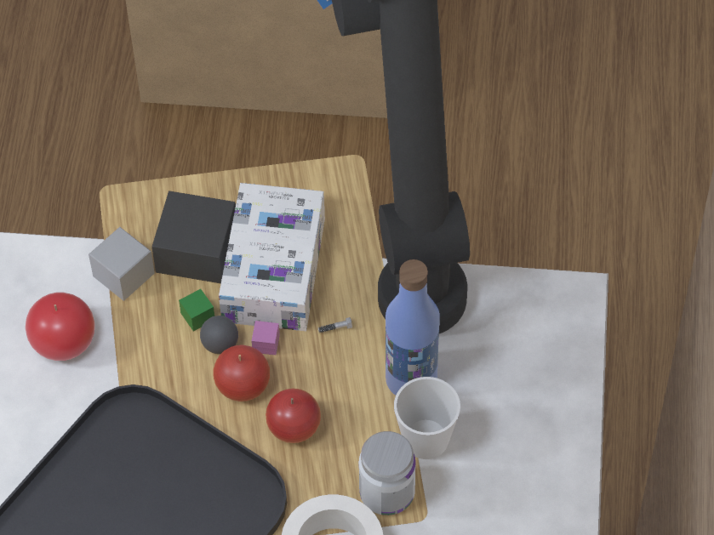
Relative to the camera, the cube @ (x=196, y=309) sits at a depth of 2.66 m.
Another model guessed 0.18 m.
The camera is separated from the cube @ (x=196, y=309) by 2.66 m.
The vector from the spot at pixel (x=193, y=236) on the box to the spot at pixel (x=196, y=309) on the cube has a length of 0.09 m.
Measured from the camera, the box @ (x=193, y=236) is 2.68 m away.
